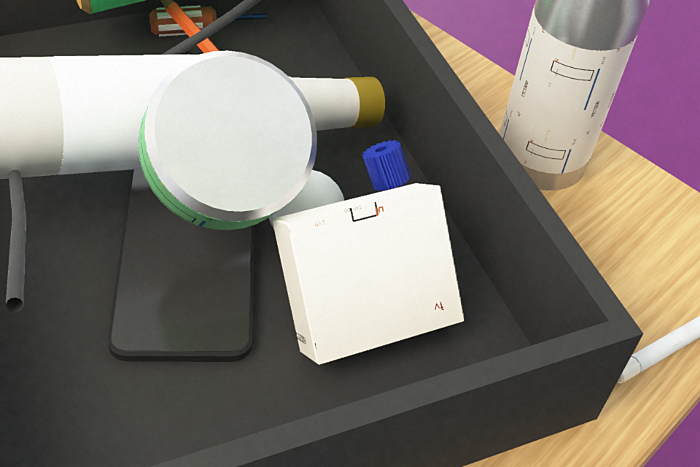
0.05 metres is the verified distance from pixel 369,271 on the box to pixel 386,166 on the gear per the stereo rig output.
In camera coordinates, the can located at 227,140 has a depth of 0.38 metres.
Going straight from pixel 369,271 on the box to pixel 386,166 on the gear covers 0.05 metres.
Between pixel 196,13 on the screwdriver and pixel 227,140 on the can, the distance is 0.18 metres.
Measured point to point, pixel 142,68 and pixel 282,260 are 0.1 metres apart.
